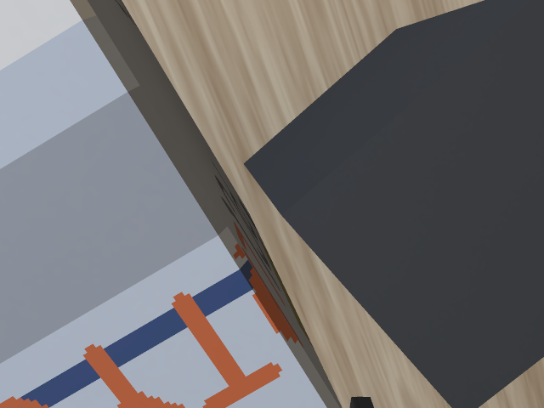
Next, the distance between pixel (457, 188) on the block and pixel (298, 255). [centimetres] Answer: 5.1 centimetres
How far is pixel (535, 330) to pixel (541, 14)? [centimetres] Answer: 4.3 centimetres
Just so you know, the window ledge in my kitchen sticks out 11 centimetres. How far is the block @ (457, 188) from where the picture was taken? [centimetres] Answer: 6 centimetres
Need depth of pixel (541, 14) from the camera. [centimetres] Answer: 5.6 centimetres
